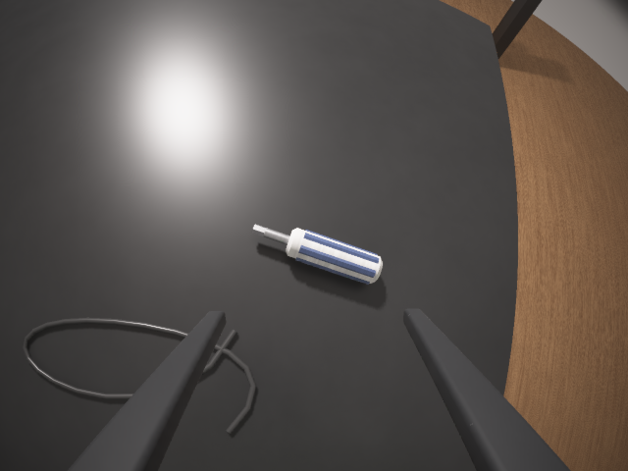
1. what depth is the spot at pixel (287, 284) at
259 mm.
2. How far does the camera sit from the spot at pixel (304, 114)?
326 mm.
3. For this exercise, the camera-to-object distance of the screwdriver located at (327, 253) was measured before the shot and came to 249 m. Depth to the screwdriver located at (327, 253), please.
249 m can't be right. It looks like about 249 mm.
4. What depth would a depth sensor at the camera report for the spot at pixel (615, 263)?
1577 mm.
